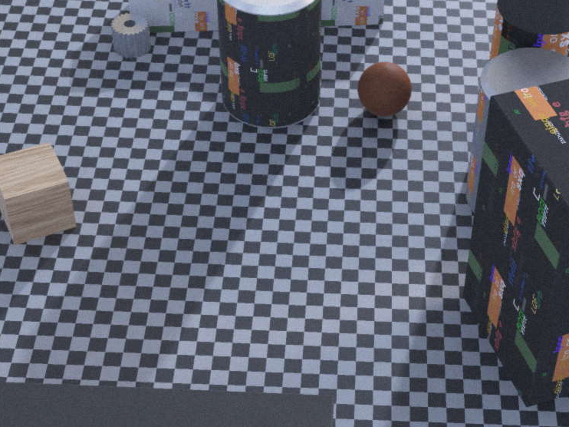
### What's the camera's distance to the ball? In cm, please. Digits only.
93.8

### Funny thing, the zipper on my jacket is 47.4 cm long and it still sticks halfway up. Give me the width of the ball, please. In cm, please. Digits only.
4

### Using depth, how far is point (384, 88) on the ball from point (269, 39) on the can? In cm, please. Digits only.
9.8

